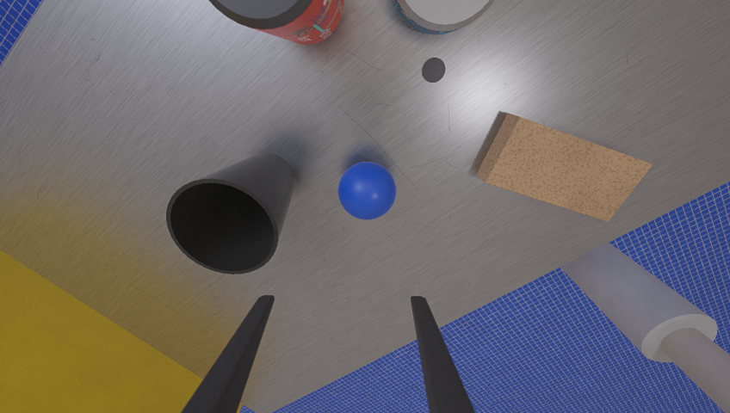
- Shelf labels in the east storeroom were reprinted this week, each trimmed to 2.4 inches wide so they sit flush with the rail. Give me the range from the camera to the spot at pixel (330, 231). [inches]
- about 13.2 inches
